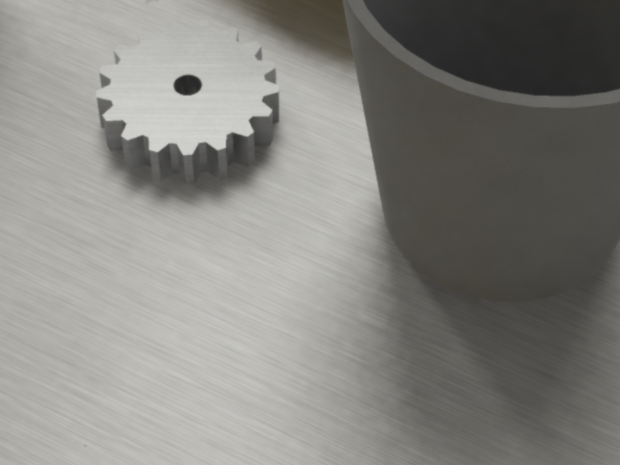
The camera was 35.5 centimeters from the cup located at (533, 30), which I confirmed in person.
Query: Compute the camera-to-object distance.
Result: 35.5 centimeters
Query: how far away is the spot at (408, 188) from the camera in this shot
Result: roughly 32.2 centimeters
